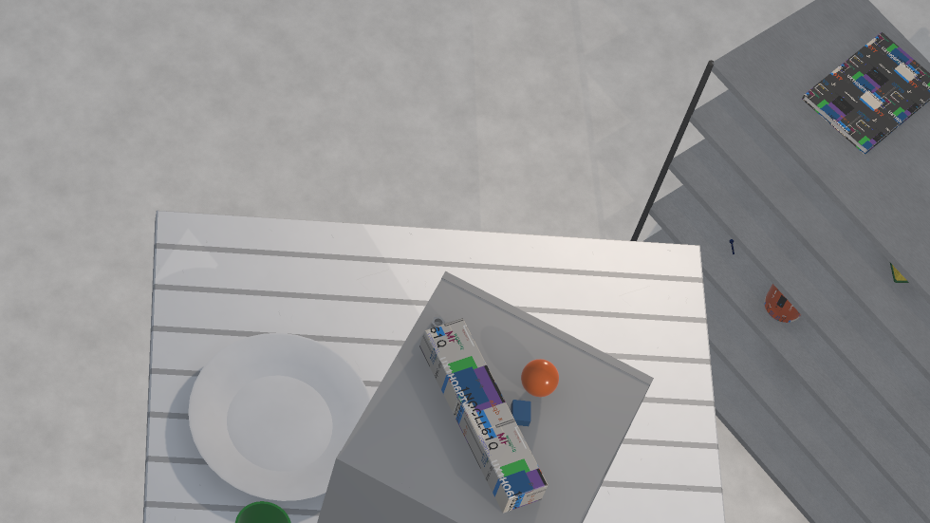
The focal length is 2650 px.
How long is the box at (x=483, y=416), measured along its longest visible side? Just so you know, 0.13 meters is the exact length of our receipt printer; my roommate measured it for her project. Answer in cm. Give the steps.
Distance ≈ 273.4 cm
Edges: (438, 325), (527, 503)
Apparent span = √((527 − 438)² + (503 − 325)²) = 199 px
Real span = distance × apparent span ÷ focal length = 273.4 × 199 ÷ 2650 = 20.5 cm
